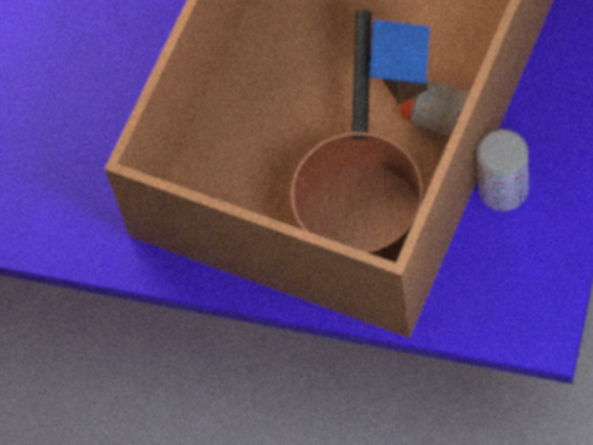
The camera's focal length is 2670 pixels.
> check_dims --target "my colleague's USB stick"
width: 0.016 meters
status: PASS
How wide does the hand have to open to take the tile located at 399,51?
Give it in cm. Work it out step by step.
Depth ≈ 348.1 cm
Opposite edges: (371, 49), (427, 53)
Apparent size = √((427 − 371)² + (53 − 49)²) = 56 px
Actual size = depth × apparent size / focal length = 348.1 × 56 / 2670 = 7.3 cm
